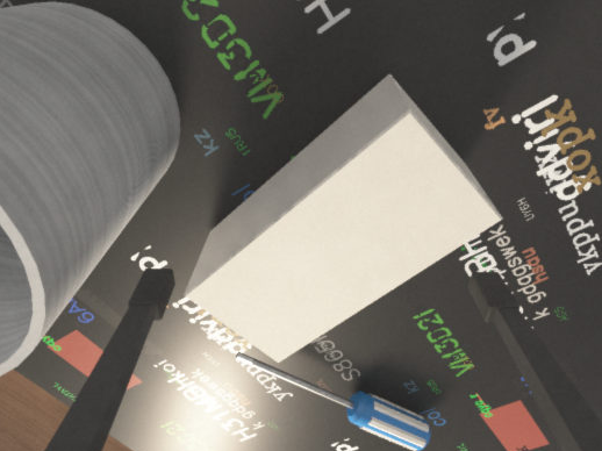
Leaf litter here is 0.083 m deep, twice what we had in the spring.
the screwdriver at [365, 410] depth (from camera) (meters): 0.272
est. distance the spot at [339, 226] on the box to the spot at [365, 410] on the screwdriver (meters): 0.164
